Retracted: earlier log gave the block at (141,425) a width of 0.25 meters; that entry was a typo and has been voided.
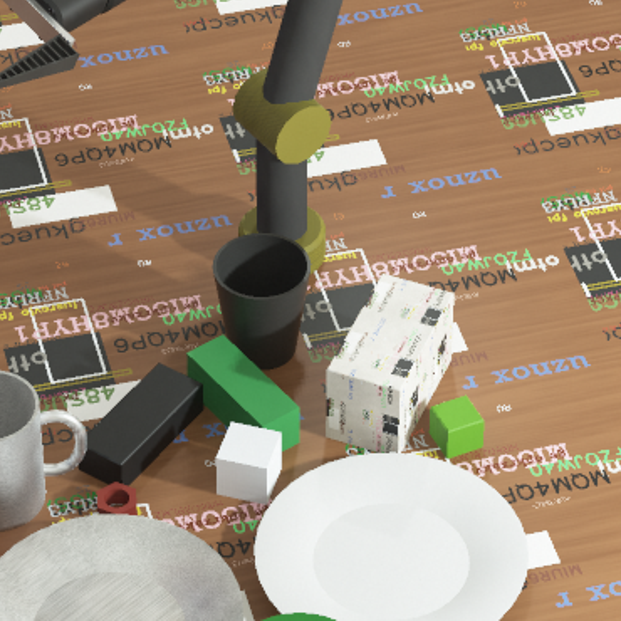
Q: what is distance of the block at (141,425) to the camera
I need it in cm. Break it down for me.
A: Physical span ~ 5.3 cm
Endpoints: (118, 403), (163, 448)
Span in pixels = sqrt((163 - 118)**2 + (448 - 403)**2) = 64 px
Focal length ~ 3240 px
Distance = focal length * physical span / span in pixels = 3240 * 5.3 / 64 = 268.3 cm
